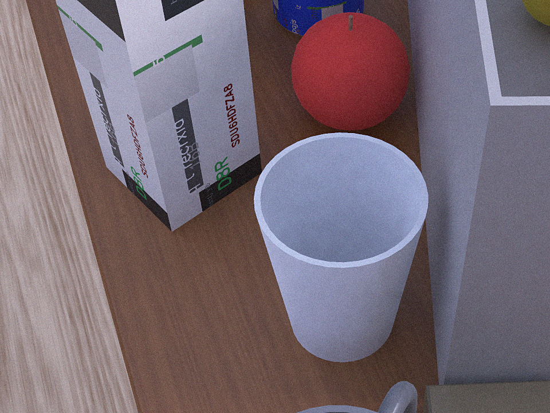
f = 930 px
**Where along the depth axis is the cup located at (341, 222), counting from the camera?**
Approx. 50 centimetres

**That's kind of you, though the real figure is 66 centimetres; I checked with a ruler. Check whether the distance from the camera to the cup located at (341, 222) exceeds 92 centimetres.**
No

